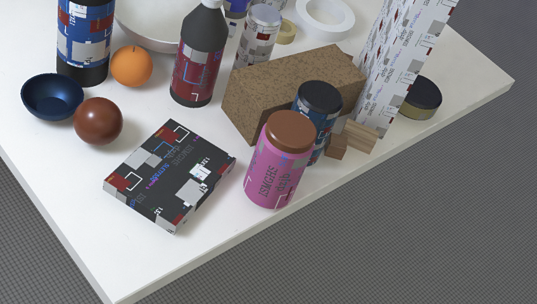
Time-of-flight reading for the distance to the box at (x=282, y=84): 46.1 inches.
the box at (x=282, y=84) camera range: 46.1 inches
